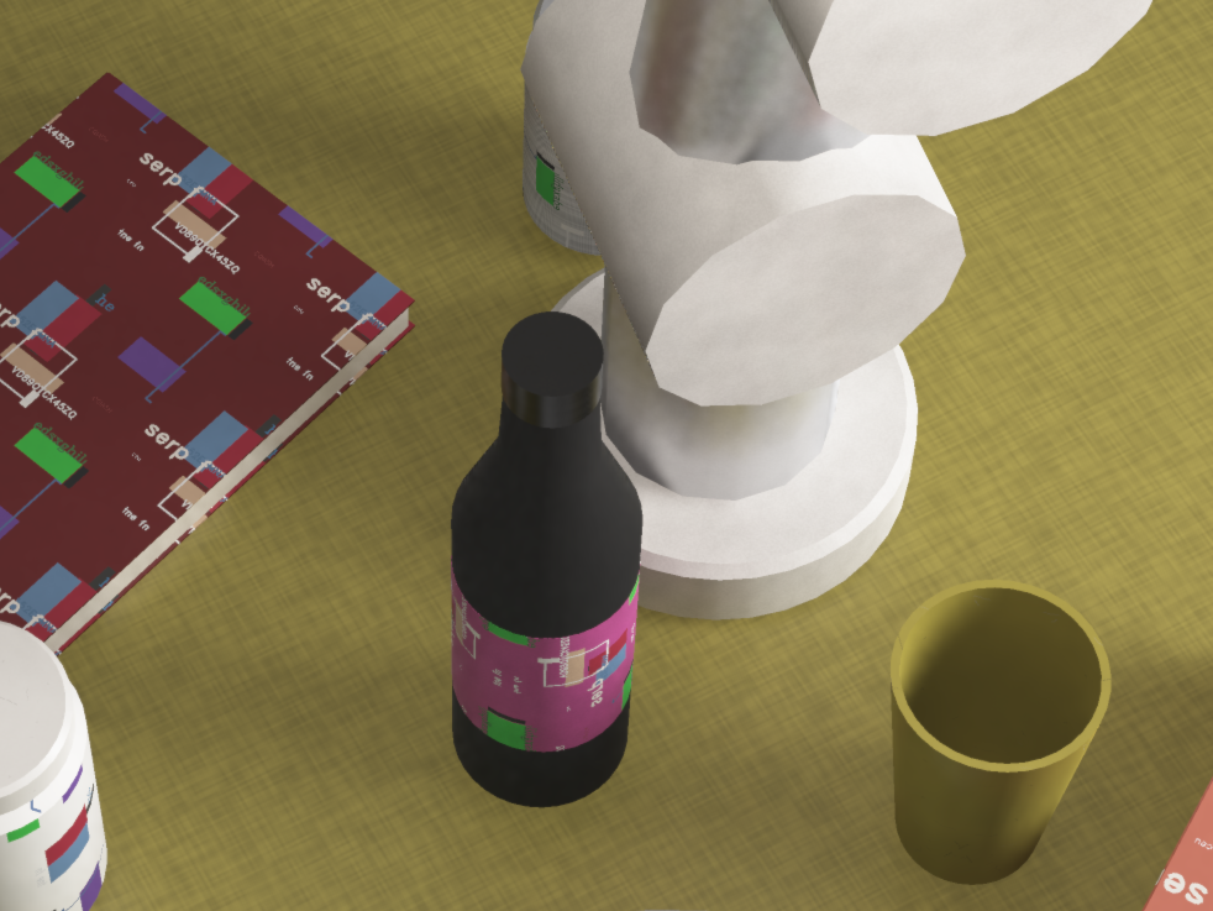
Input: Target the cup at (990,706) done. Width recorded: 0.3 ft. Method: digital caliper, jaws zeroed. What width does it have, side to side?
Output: 0.3 ft
